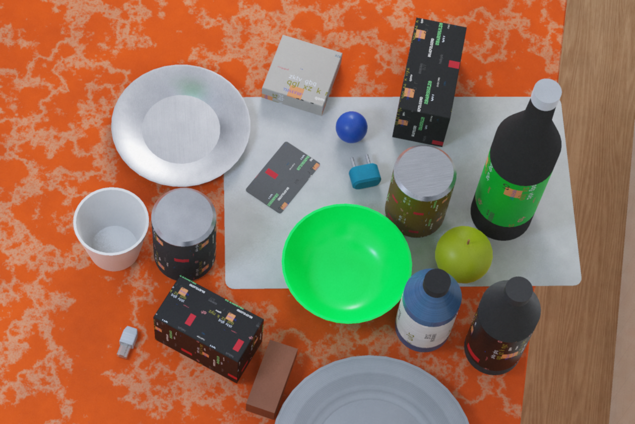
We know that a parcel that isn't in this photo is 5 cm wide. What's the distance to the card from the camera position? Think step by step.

Actual span ~ 5.3 cm
Endpoints: (266, 164), (299, 190)
Span in pixels = sqrt((299 - 266)**2 + (190 - 164)**2) = 42 px
Focal length ~ 1610 px
Distance = focal length * actual span / span in pixels = 1610 * 5.3 / 42 = 203.2 cm
